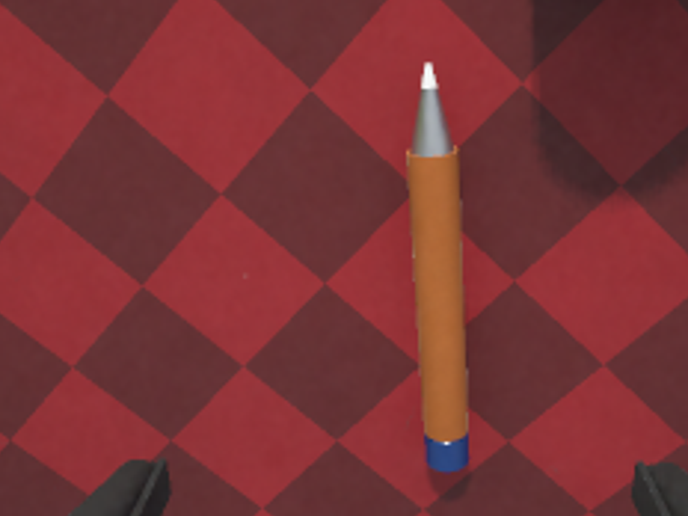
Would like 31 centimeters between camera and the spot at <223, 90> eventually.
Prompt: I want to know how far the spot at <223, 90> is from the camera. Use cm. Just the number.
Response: 22.7

